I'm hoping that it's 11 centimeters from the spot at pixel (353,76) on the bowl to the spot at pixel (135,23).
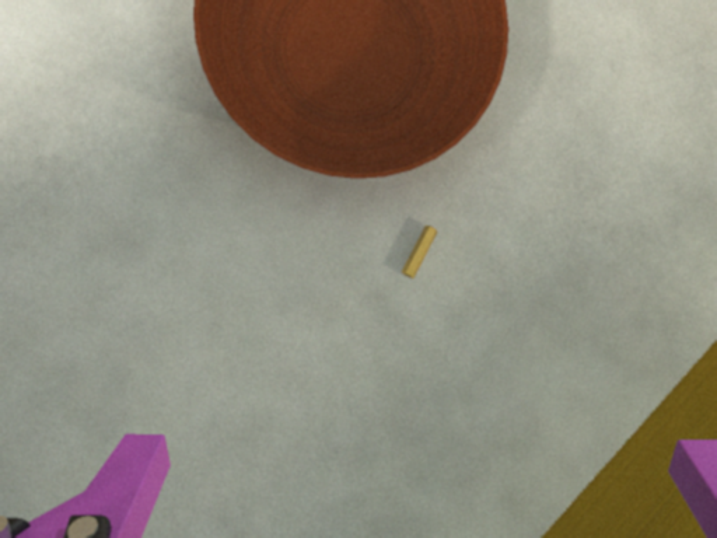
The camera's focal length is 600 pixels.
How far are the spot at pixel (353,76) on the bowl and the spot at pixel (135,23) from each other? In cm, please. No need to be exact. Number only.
14
